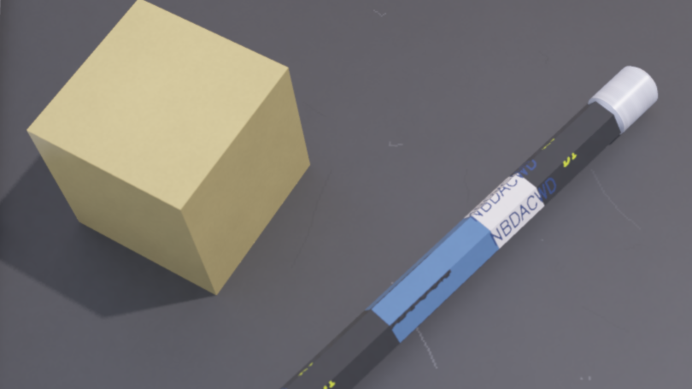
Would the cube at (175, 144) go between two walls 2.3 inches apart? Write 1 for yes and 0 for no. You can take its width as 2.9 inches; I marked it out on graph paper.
0
